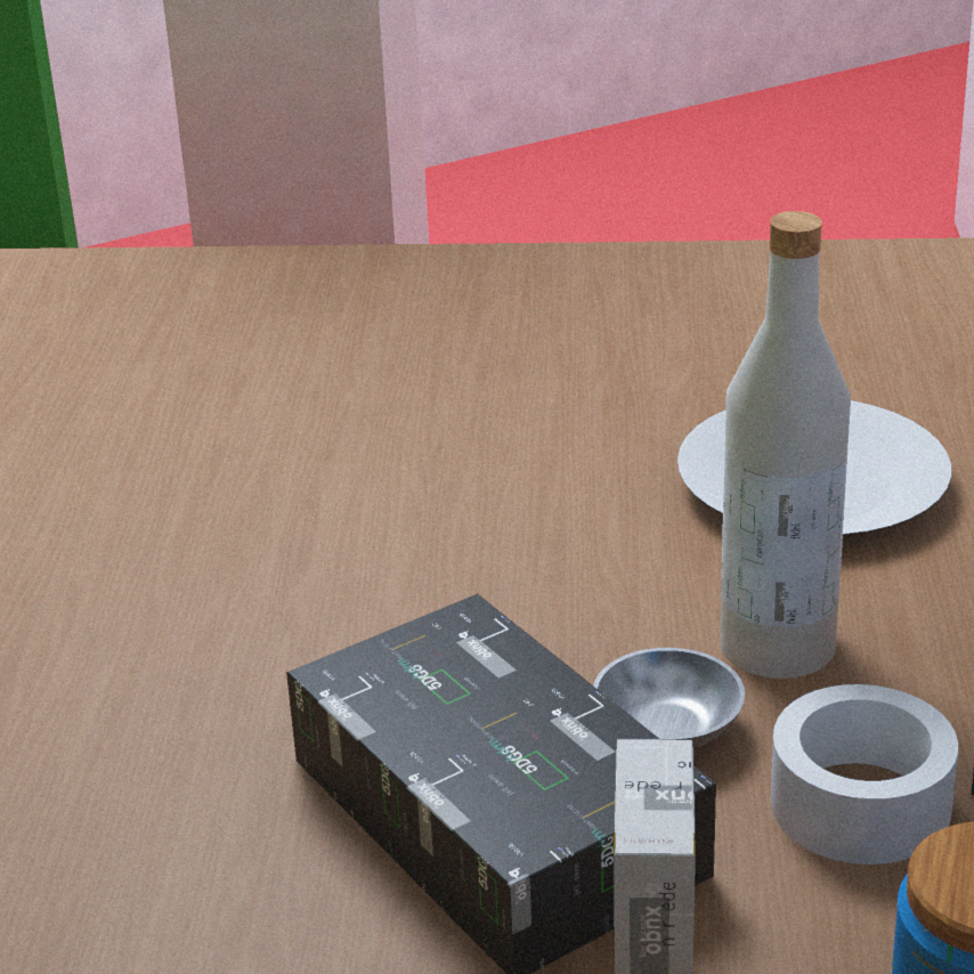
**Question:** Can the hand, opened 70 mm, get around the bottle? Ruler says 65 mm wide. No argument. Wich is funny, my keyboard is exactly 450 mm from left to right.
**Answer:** yes

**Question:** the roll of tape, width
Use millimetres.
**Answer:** about 90 mm

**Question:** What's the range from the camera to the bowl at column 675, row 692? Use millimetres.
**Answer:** about 1131 mm

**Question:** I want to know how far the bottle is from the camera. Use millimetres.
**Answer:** about 1082 mm

